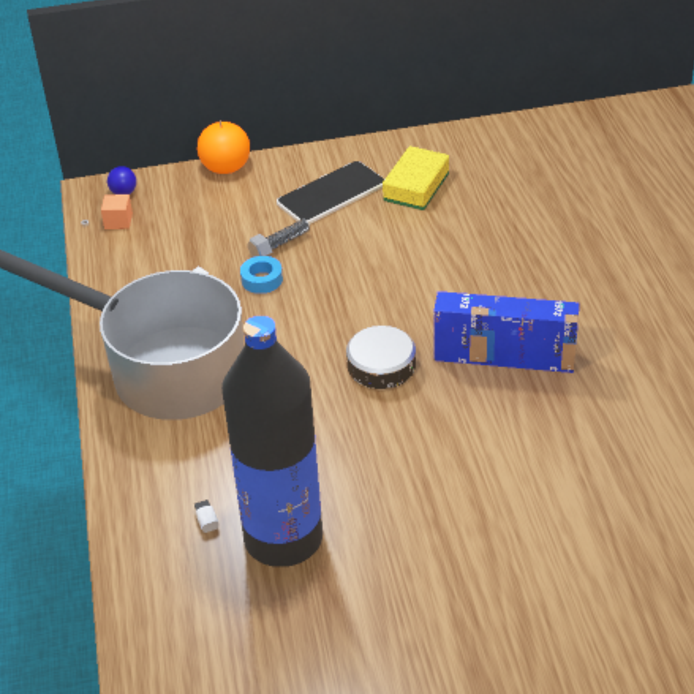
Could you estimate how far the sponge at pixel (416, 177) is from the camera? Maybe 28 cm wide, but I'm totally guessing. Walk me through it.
Physical span ≈ 7.1 cm
Endpoints: (396, 165), (436, 191)
Span in the image = √((436 − 396)² + (191 − 165)²) = 48 px
Focal length ≈ 1370 px
Depth = focal length × physical span ÷ span in the image = 1370 × 7.1 ÷ 48 = 202.6 cm
